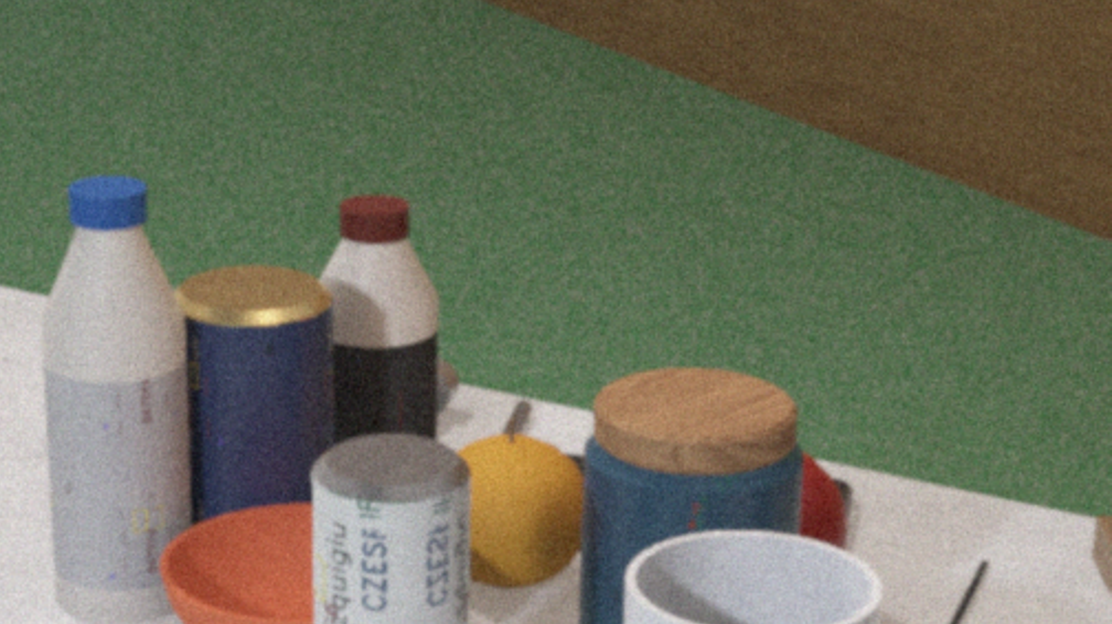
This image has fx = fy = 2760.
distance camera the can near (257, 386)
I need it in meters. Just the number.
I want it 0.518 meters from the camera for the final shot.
1.107
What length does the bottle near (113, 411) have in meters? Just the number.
0.179
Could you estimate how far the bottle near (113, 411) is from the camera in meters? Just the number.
1.079
